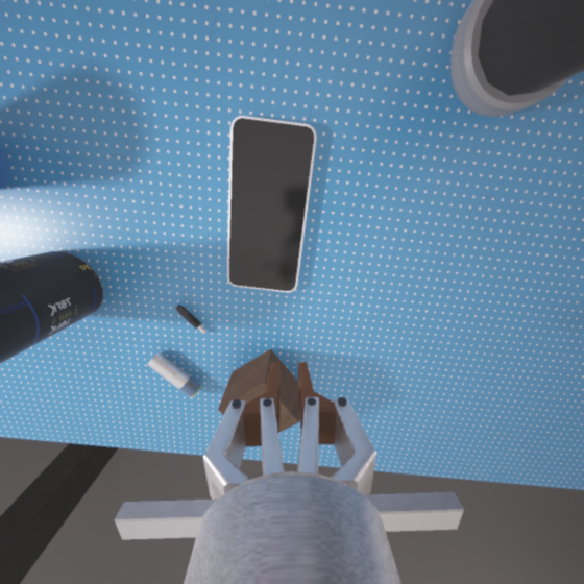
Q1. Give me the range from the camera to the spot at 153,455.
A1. about 155.4 centimetres

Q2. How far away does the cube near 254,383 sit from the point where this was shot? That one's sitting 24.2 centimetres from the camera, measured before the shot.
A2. 24.2 centimetres

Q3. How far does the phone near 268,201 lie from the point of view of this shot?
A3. about 22.2 centimetres

